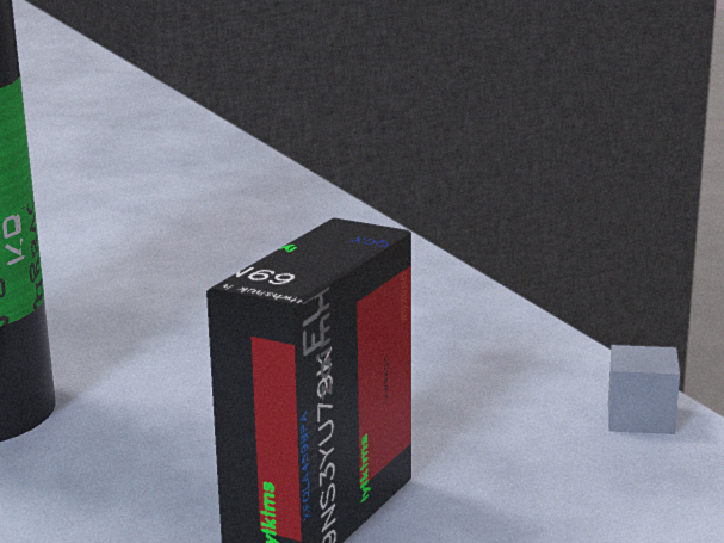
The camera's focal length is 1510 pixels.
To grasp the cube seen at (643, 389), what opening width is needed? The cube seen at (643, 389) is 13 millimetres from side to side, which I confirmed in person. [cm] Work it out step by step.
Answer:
Actual size ≈ 1.3 cm (as stated)
So the width is 1.3 cm.
